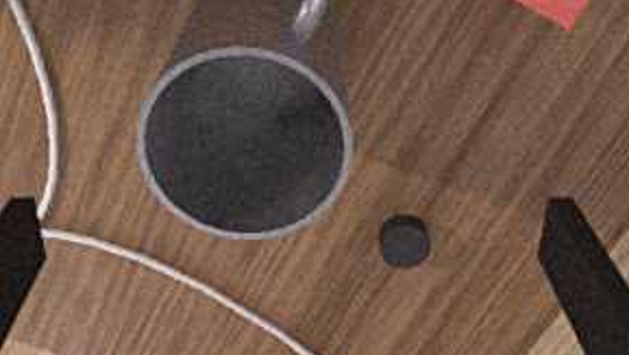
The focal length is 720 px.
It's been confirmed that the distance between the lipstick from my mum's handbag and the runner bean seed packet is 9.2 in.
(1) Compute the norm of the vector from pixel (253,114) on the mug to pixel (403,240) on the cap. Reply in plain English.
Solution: About 4.4 in apart.
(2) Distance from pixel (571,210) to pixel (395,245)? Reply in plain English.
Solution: Somewhere around 10.6 in.
